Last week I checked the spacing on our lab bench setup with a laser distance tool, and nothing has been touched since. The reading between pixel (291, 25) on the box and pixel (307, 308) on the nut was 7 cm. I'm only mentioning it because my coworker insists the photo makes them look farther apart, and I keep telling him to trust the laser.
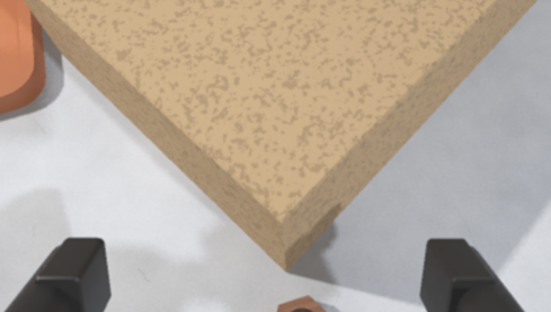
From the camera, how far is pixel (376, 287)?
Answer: 12.6 cm
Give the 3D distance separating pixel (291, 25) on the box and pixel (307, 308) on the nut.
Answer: 7 cm
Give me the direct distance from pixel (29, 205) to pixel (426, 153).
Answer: 12.3 cm
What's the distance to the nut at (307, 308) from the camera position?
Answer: 11.7 cm
